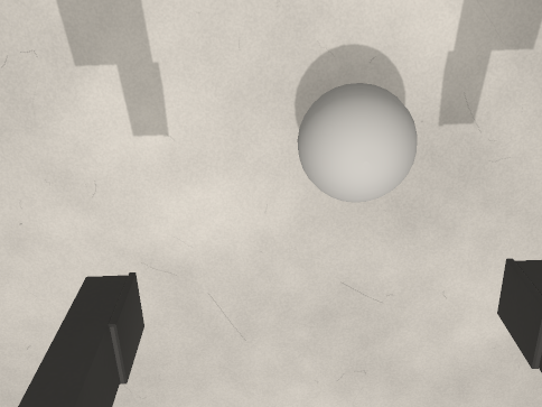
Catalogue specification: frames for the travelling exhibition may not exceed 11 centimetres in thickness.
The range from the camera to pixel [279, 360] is 21.8 centimetres.
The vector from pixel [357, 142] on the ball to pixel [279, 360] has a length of 10.6 centimetres.
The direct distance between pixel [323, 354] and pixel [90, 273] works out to 9.2 centimetres.
